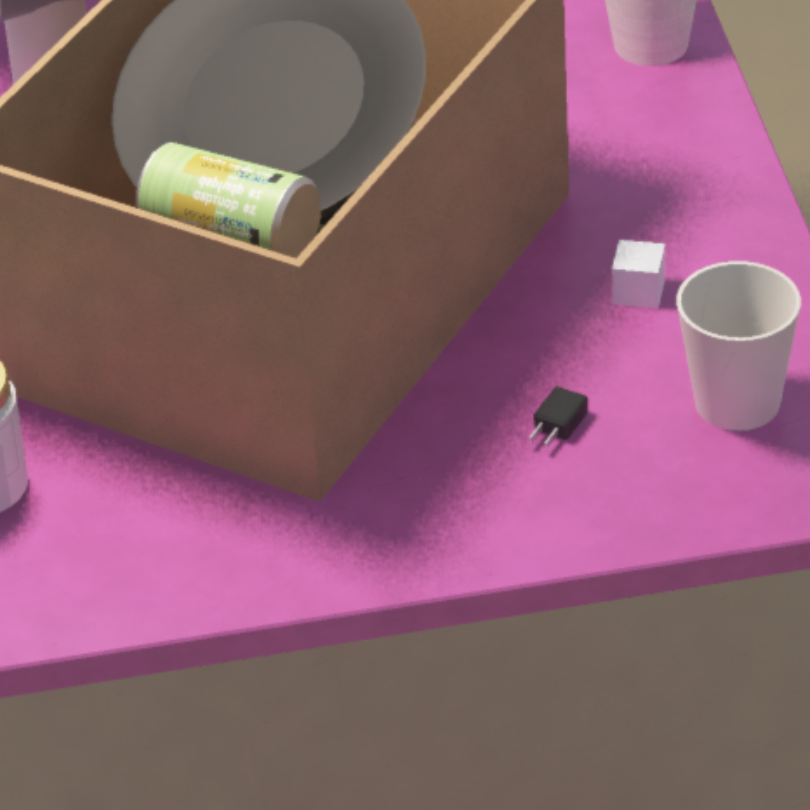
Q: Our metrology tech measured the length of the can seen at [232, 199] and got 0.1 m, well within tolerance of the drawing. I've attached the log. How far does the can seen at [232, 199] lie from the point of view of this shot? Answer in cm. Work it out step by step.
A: Actual span = 10.0 cm, as given
Endpoints: (142, 169), (318, 223)
Apparent span = sqrt((318 - 142)^2 + (223 - 169)^2) = 184 px
Focal length: about 3610 px
Distance from the camera = focal length * actual span / apparent span = 3610 * 10.0 / 184 = 196.2 cm
